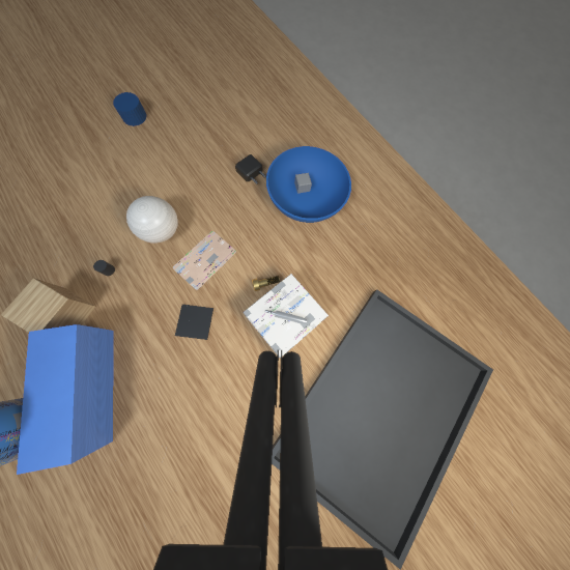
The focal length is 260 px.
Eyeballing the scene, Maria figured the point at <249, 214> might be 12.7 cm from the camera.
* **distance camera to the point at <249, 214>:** 42.8 cm
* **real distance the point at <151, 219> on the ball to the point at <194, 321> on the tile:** 15.2 cm
